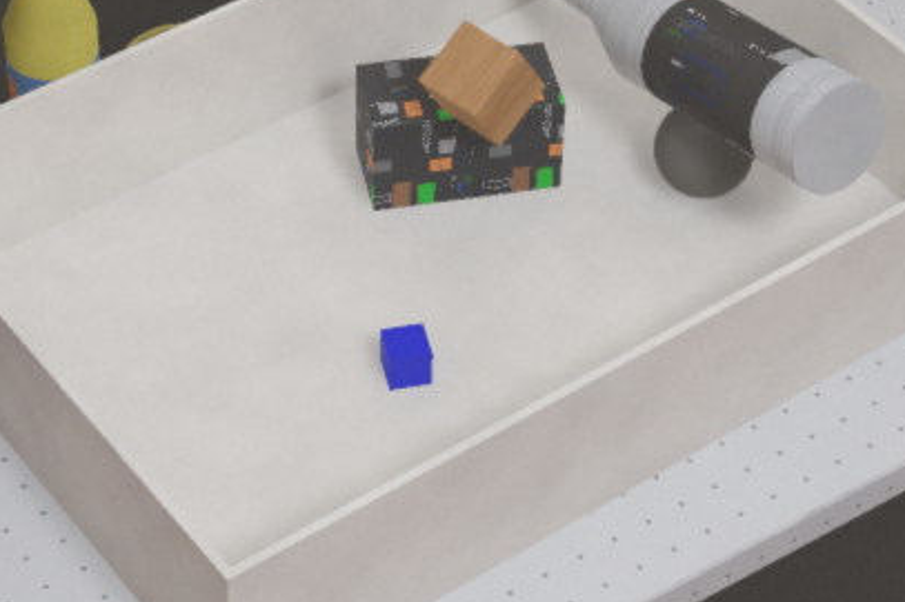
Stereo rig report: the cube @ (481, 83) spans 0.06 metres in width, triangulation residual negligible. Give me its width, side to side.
0.06 metres
